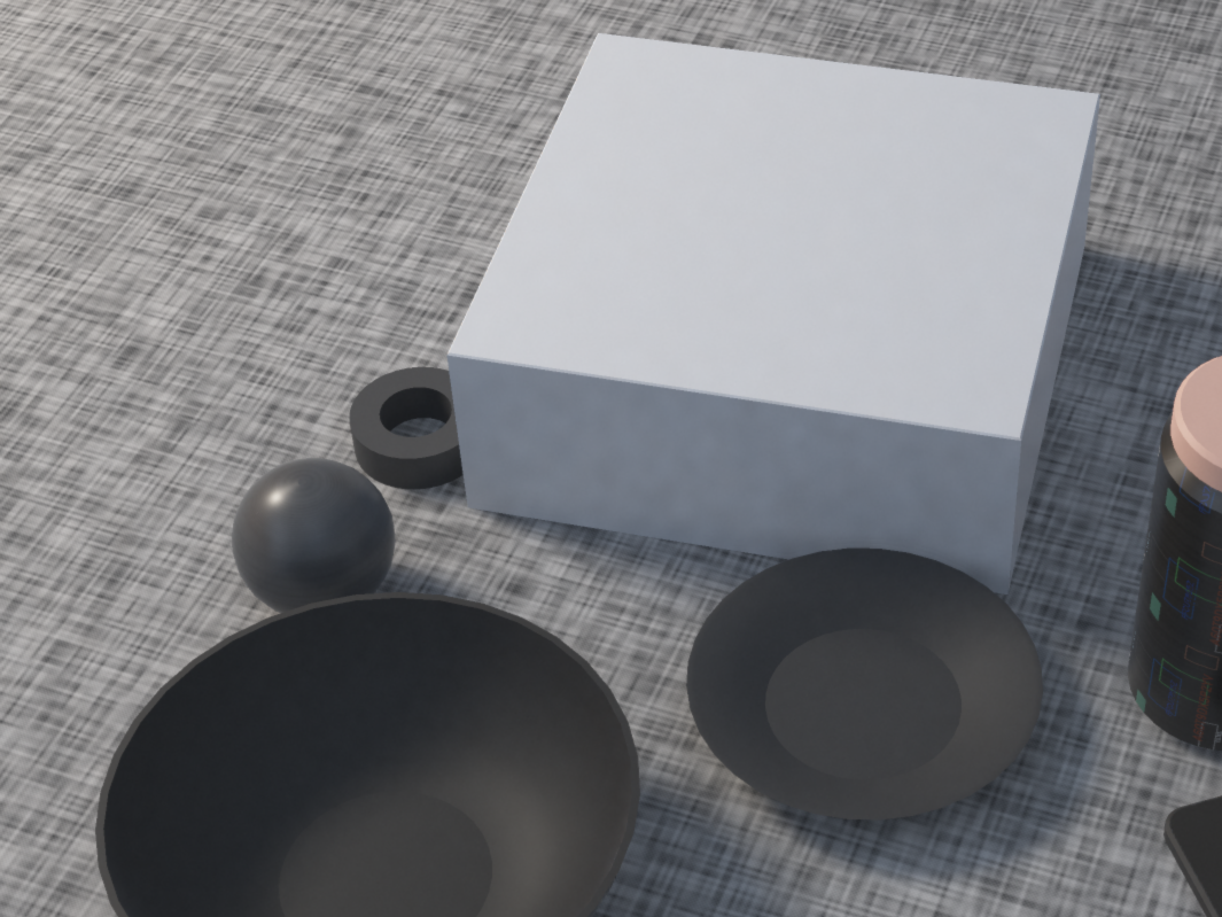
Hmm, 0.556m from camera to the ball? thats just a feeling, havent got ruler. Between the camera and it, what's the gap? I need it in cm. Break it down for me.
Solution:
Actual size ≈ 6.5 cm
Endpoints: (231, 548), (391, 514)
Size in the image = √((391 - 231)² + (548 - 514)²) = 164 px
Focal length ≈ 2500 px
Depth = focal length · actual size / size in the image = 2500 · 6.5 / 164 = 99.1 cm
